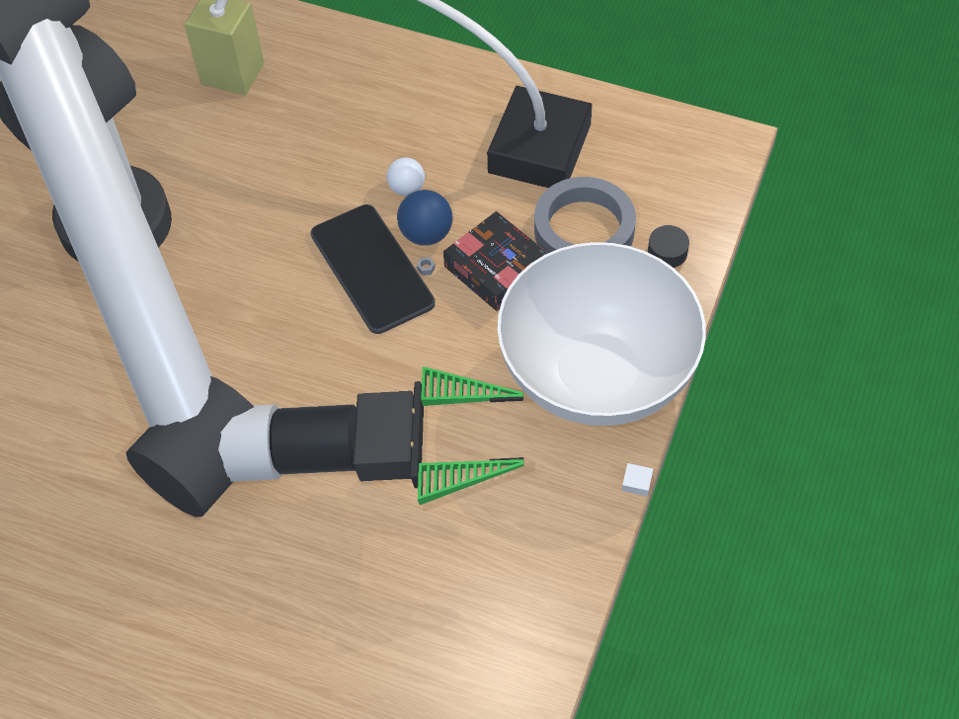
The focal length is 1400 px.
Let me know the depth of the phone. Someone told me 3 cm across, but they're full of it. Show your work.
Actual size ~ 7.2 cm
Edge pixels: (343, 286), (401, 249)
Size in the image = sqrt((401 - 343)**2 + (286 - 249)**2) = 69 px
Depth = focal length * actual size / size in the image = 1400 * 7.2 / 69 = 146.1 cm
